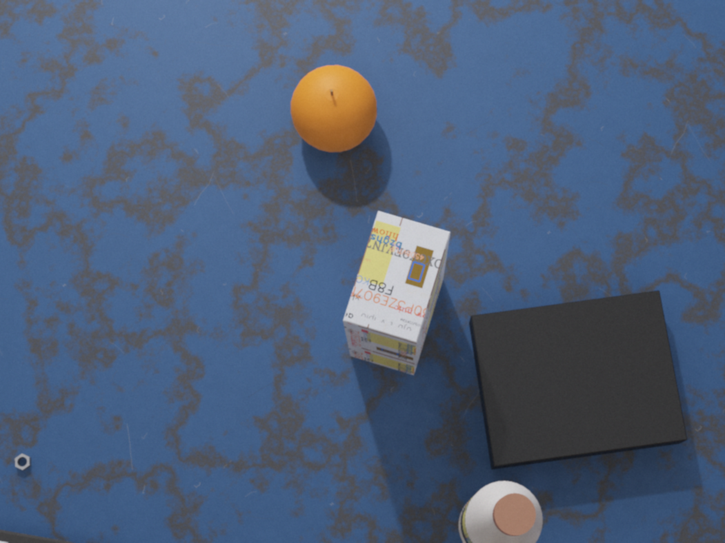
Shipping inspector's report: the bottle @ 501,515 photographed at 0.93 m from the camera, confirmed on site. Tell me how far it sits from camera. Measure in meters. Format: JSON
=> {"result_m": 0.93}
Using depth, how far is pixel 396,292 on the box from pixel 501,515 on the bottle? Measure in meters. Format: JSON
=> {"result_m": 0.201}
